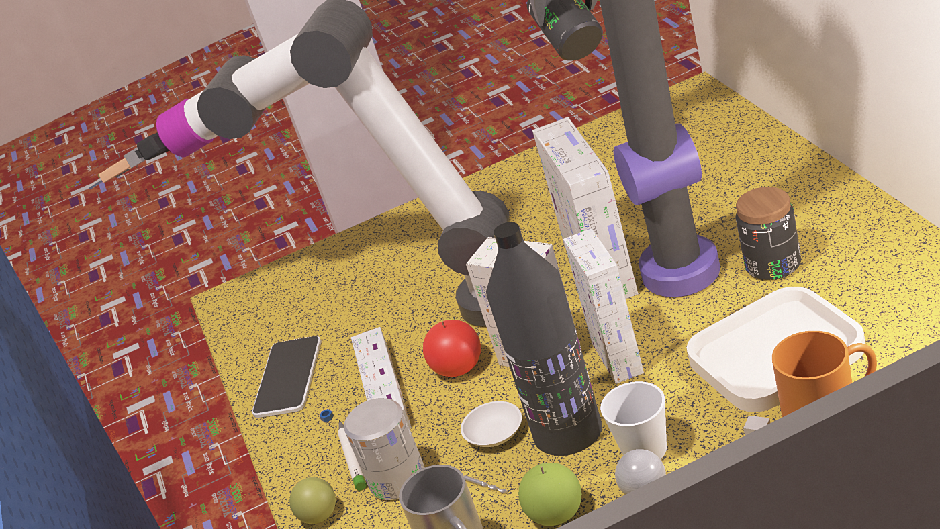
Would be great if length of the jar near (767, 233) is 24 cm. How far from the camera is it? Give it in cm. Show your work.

True size ≈ 12.4 cm
Opposite edges: (760, 187), (775, 278)
Size in the image = sqrt((775 - 760)^2 + (278 - 187)^2) = 92 px
Focal length ≈ 1330 px
Depth = focal length * true size / size in the image = 1330 * 12.4 / 92 = 179.3 cm
